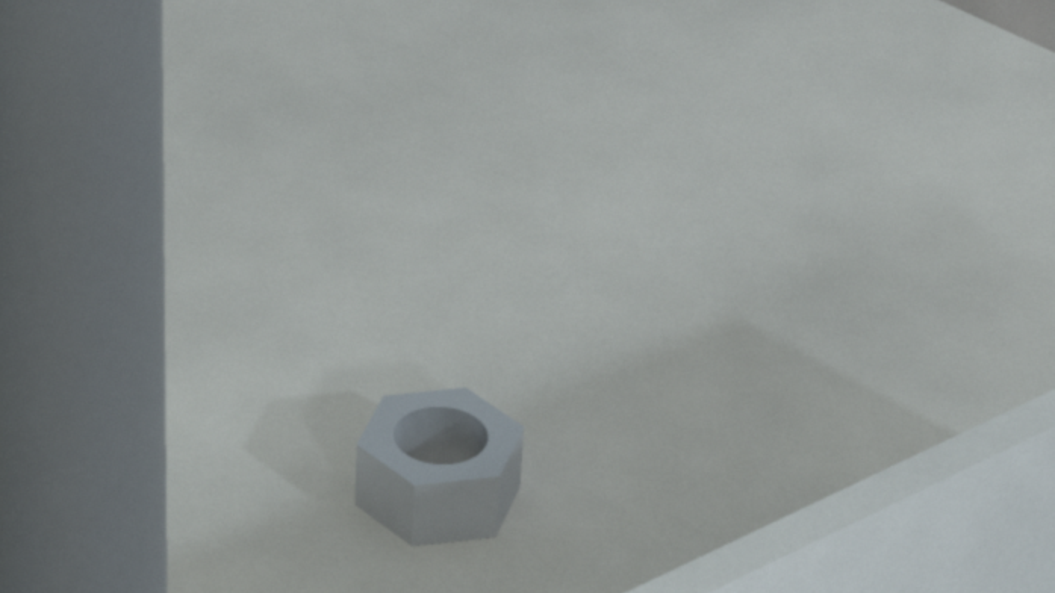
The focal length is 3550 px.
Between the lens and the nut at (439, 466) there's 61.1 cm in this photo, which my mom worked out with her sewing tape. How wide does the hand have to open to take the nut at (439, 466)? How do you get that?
Distance ≈ 61.1 cm (from the question)
Edges: (356, 466), (521, 466)
Size in the image = 521 - 356 = 165 px
True size = distance × size in the image / focal length = 61.1 × 165 / 3550 = 2.8 cm
